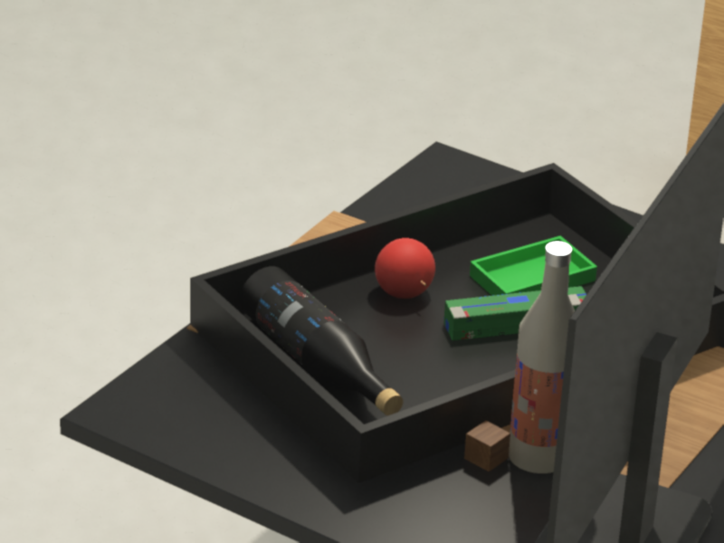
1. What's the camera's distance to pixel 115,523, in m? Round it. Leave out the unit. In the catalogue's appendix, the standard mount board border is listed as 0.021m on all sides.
4
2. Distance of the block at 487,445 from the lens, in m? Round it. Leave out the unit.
3.1
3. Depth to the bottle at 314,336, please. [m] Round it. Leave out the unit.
3.2
